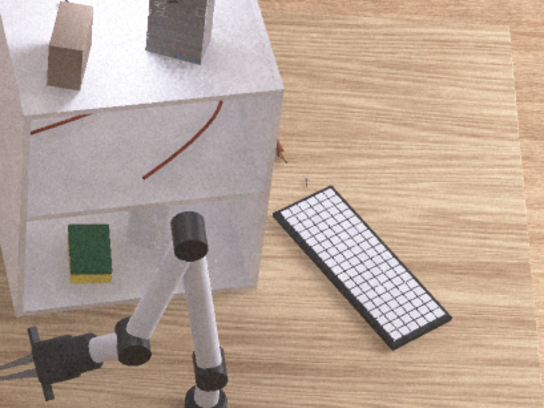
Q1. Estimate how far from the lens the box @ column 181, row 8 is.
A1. Roughly 4.64 meters from the viewpoint.

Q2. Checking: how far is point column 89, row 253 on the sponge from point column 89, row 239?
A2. My estimate is 0.03 meters.

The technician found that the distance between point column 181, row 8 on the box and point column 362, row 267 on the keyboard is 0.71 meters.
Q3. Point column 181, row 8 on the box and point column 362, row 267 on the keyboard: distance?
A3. Using the given value, 0.71 meters.

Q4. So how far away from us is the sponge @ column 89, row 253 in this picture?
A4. That's 5.06 meters.

